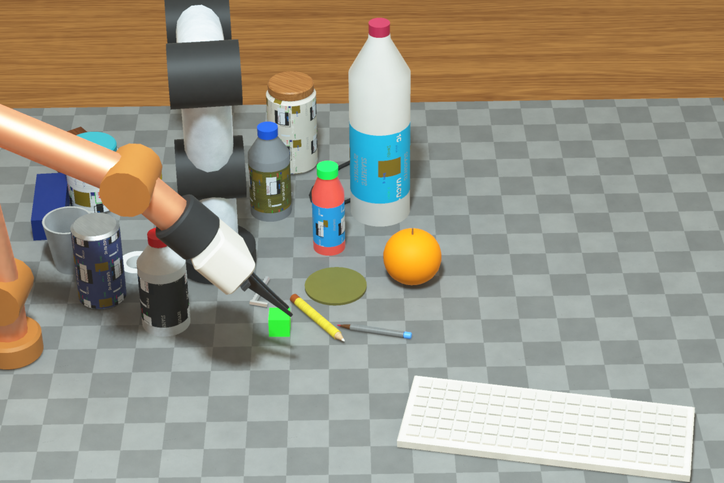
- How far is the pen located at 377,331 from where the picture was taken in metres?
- Approximately 2.41 m
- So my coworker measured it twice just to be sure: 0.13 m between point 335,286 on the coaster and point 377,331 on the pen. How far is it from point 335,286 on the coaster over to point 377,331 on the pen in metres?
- 0.13 m
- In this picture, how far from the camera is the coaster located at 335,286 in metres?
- Approximately 2.65 m
